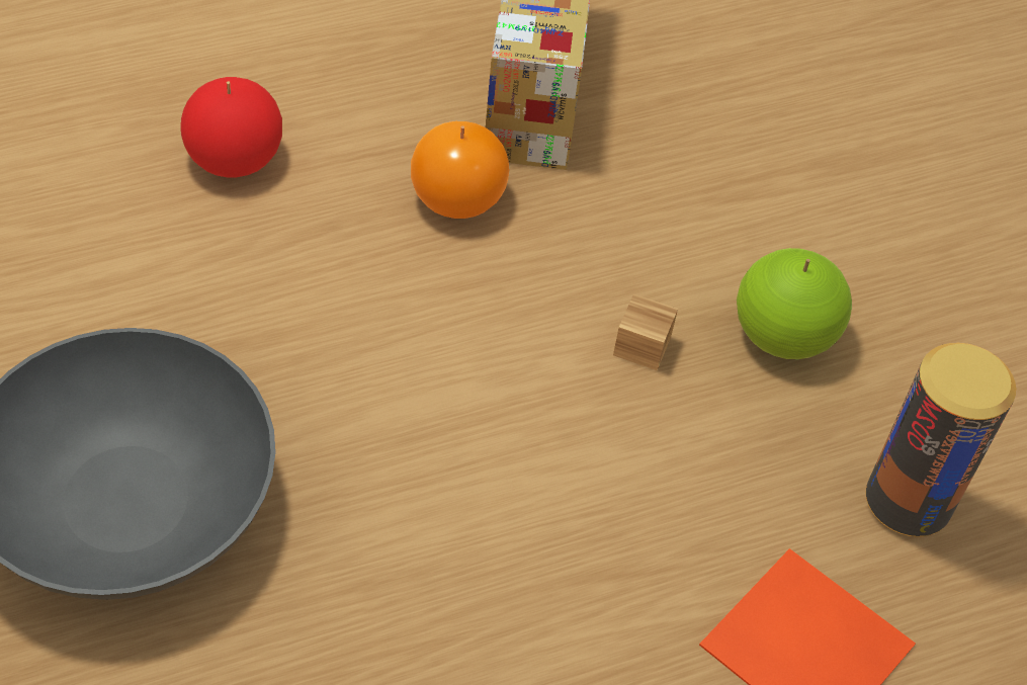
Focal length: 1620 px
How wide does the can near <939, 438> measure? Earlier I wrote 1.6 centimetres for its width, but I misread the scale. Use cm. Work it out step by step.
Distance from the camera ≈ 93.4 cm
Opposite edges: (896, 416), (980, 462)
Span in pixels = √((980 - 896)² + (462 - 416)²) = 96 px
Real span = distance from the camera · span in pixels / focal length = 93.4 · 96 / 1620 = 5.5 cm
